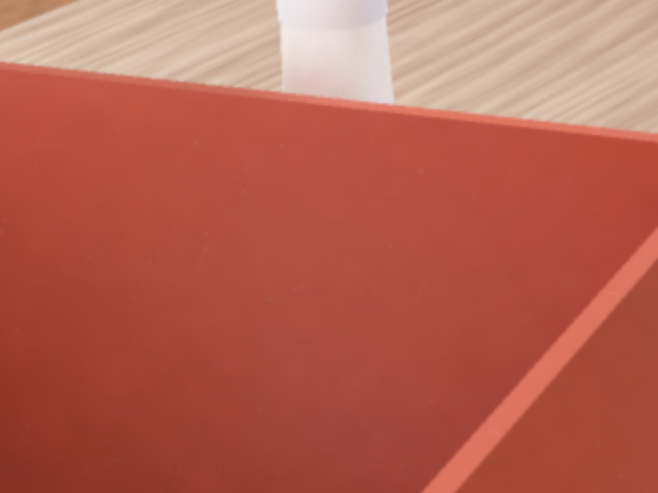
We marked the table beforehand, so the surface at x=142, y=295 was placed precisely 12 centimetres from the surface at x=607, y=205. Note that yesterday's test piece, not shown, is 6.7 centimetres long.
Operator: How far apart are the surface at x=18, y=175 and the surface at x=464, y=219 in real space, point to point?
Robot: about 11.3 centimetres
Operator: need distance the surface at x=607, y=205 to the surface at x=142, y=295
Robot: 12 centimetres
